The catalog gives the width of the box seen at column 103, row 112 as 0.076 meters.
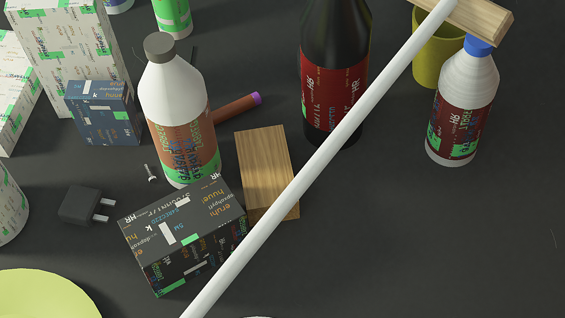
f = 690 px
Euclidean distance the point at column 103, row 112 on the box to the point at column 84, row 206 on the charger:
0.111 meters
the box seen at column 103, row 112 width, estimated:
0.076 meters
